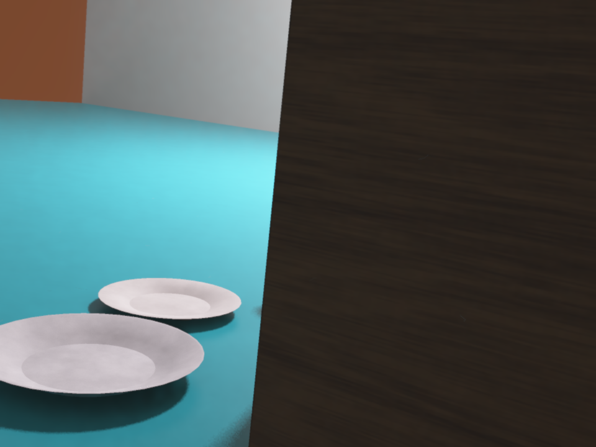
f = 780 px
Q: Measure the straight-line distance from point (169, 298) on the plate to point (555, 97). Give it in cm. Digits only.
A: 78
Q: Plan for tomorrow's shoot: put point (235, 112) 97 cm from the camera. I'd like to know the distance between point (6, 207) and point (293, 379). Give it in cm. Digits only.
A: 129.8
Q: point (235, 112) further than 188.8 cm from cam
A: Yes
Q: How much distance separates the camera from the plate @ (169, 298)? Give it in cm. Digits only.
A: 108.9
